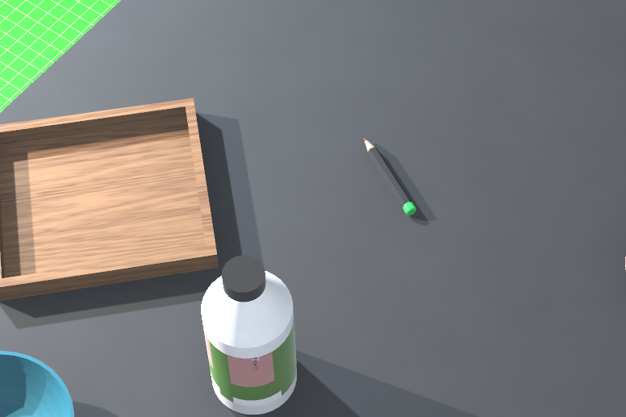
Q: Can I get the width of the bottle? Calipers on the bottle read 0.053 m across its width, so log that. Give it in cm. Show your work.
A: True size ~ 5.3 cm (your figure)
Answer: 5.3 cm
